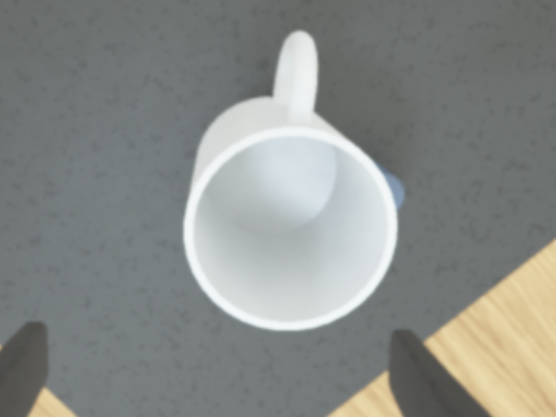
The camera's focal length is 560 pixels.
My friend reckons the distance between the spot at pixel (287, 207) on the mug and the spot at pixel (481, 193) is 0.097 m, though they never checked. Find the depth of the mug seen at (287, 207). about 0.331 m
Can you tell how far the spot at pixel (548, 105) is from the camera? about 0.333 m
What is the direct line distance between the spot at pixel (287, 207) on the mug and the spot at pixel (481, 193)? about 0.116 m
